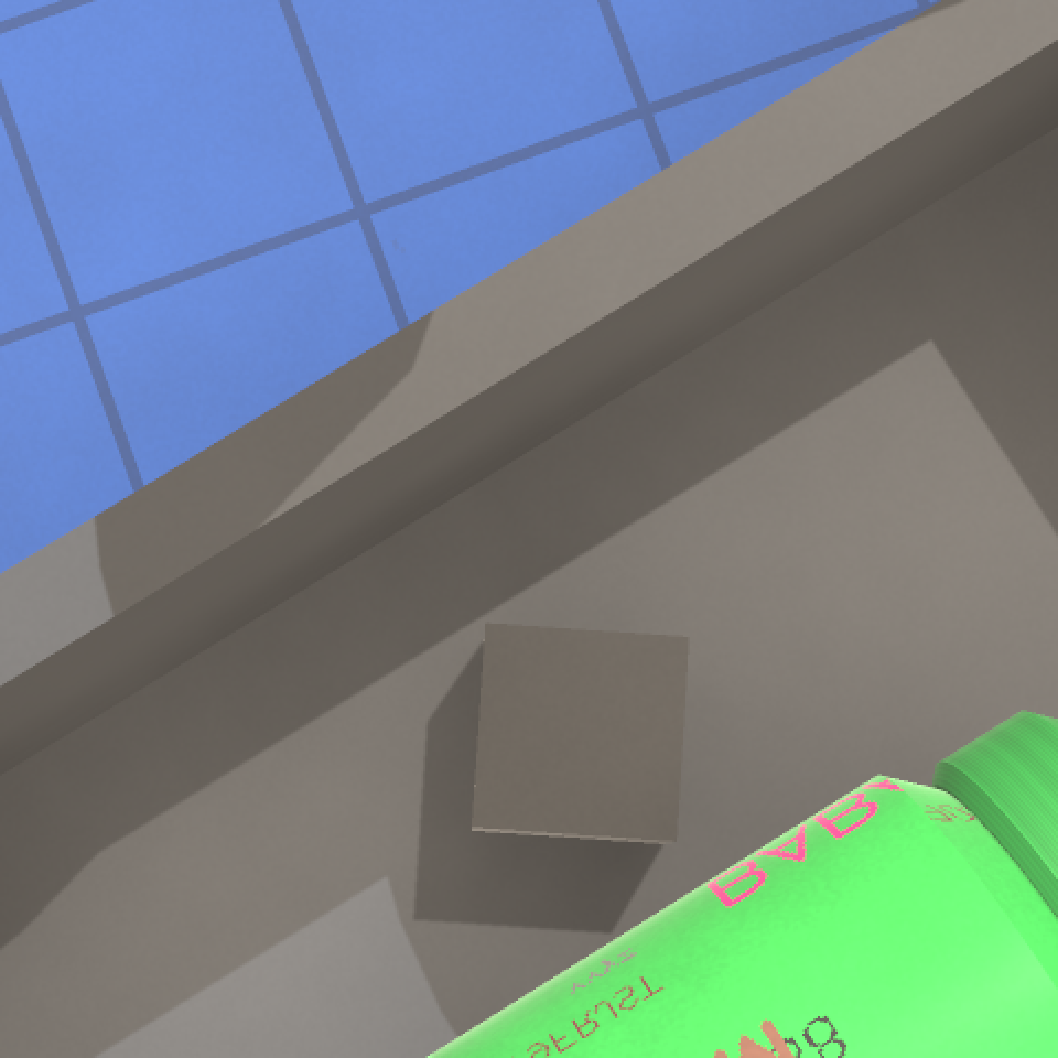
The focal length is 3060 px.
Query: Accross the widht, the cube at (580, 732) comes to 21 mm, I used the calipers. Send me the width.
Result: From what you told me, 21 mm.
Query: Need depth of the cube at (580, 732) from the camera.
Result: That's 314 mm.
